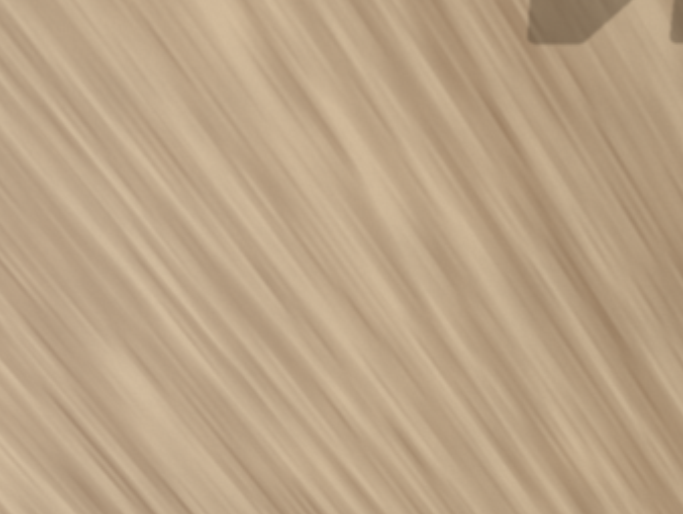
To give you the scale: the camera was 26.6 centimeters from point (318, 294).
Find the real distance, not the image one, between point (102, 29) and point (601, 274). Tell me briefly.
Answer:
I get 12.9 centimeters.
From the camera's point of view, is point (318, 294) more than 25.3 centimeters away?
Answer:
Yes.
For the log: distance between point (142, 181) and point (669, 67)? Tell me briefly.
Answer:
12.3 centimeters
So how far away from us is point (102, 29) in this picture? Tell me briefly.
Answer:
It's 24.8 centimeters away.
